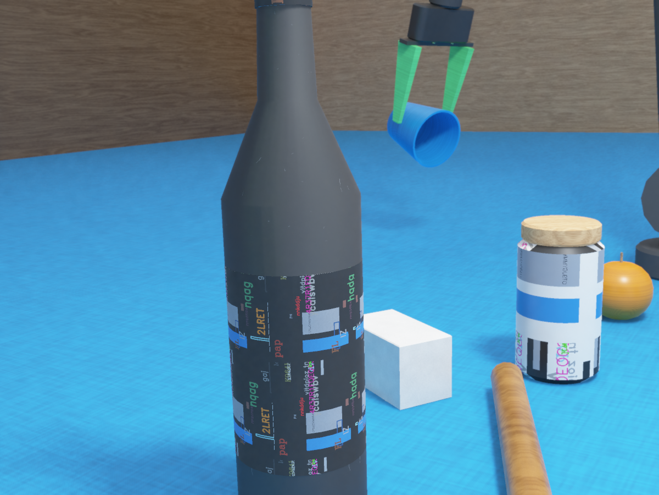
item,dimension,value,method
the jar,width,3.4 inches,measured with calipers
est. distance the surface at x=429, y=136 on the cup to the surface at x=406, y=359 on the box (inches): 33.7
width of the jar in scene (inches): 3.4
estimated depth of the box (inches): 30
